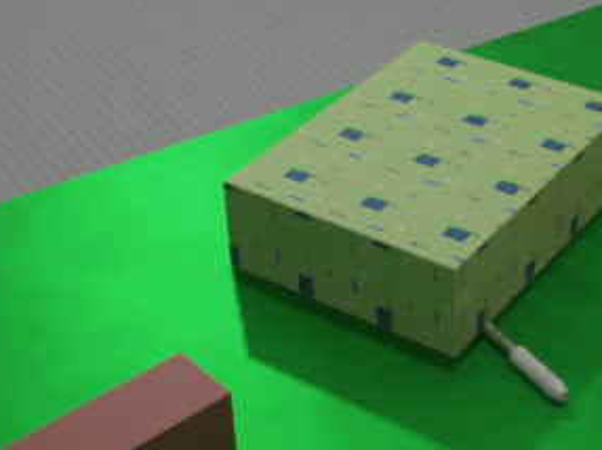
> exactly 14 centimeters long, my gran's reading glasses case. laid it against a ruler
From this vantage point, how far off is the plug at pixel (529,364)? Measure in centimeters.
I'd estimate 79 centimeters.
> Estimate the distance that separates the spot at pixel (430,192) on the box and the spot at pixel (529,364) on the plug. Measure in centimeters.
Just about 11.7 centimeters.
